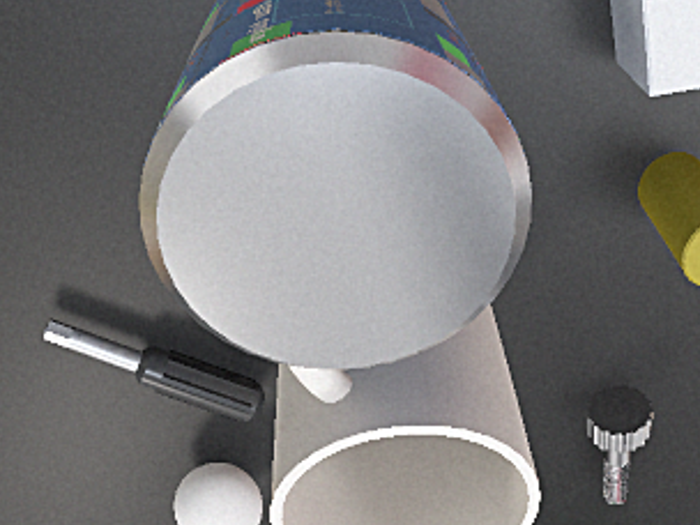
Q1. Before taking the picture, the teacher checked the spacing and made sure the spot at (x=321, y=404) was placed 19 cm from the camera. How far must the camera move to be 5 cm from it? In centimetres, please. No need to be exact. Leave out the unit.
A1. 14

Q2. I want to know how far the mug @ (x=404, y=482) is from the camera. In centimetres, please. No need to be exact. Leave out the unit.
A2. 24

